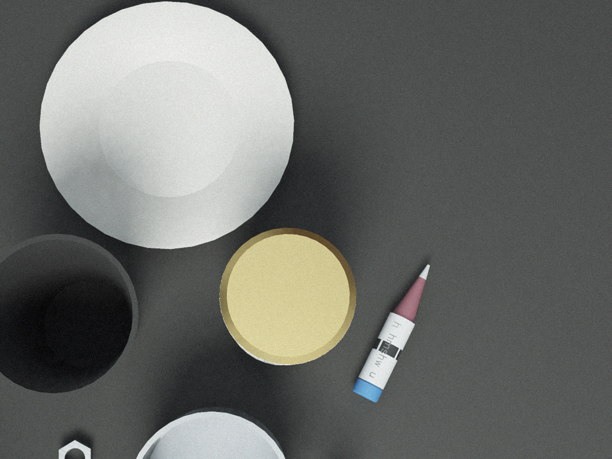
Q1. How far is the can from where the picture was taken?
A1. 566 mm.

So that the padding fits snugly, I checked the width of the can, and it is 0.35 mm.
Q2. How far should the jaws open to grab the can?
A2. It looks closer to 73 mm, so I'd double-check that 0.35 mm.

